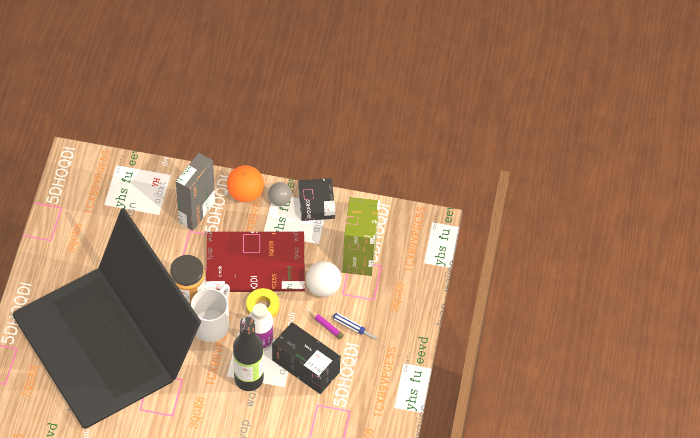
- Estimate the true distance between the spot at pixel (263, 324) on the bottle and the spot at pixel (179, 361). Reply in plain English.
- Looks like 0.19 m.
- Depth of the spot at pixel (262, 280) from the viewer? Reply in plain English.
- About 4.38 m from the camera.
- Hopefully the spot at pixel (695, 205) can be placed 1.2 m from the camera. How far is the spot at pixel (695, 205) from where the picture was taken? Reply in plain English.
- I'd estimate 5.44 m.
